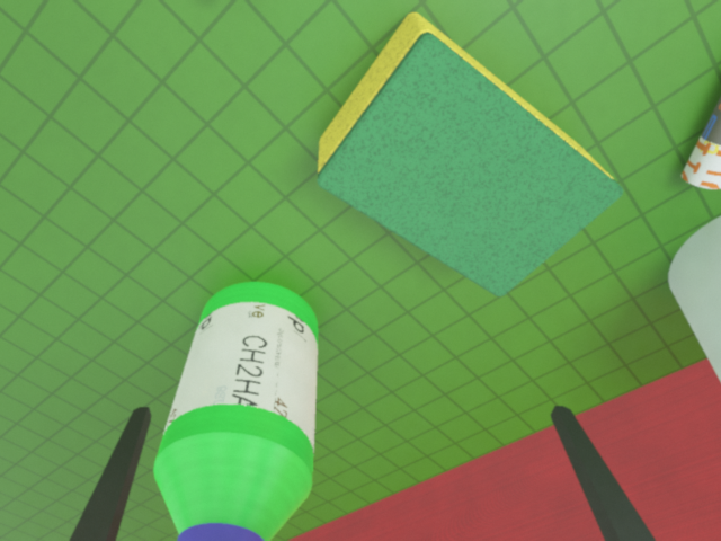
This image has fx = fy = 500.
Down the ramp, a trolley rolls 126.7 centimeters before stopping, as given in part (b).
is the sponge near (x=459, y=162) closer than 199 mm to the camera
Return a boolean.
True
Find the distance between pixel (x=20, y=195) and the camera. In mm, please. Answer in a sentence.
The camera sees pixel (x=20, y=195) at a depth of 199 mm.
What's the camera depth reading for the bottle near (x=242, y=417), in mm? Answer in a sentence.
The distance between the lens and the bottle near (x=242, y=417) is 172 mm.
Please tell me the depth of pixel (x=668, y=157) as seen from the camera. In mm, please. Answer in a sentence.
The depth at pixel (x=668, y=157) is 205 mm.
